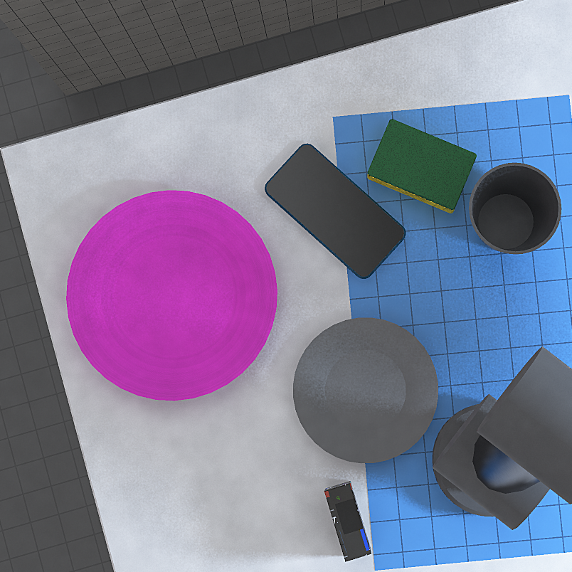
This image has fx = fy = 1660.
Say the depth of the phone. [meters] Approx. 1.7 m.
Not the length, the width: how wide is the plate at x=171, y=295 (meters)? Approx. 0.2 m.
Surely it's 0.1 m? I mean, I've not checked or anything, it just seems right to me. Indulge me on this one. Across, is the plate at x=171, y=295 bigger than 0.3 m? Nope.
